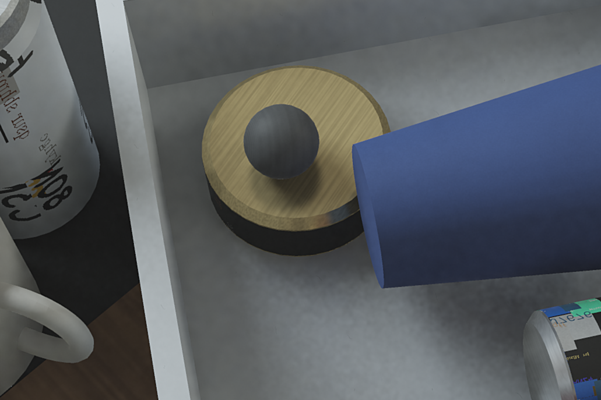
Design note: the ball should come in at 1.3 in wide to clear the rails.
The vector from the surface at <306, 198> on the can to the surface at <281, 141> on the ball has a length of 1.3 in.
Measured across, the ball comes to 1.2 in.
